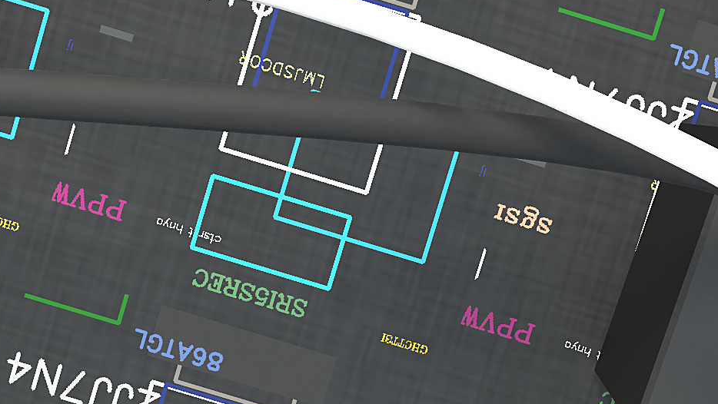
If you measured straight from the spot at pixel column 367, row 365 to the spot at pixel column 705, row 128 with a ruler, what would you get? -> Looks like 168 millimetres.
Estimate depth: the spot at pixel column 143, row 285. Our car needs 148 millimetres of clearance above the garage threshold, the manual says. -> Around 563 millimetres.
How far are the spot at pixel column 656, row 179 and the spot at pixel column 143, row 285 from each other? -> Roughly 264 millimetres in a straight line.
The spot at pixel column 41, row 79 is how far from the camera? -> Estimated at 323 millimetres.
